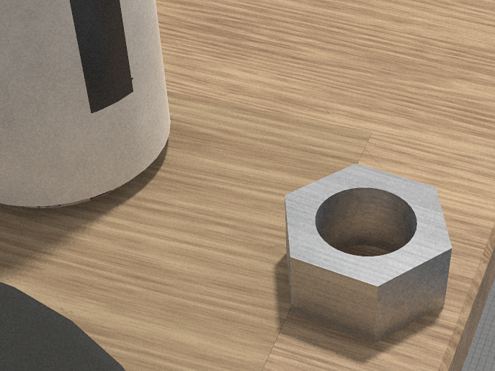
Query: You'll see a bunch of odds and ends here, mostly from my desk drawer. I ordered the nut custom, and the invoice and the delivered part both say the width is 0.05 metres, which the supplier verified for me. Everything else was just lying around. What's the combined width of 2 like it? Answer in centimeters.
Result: 10 cm
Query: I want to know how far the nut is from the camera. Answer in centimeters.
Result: 28.4 cm
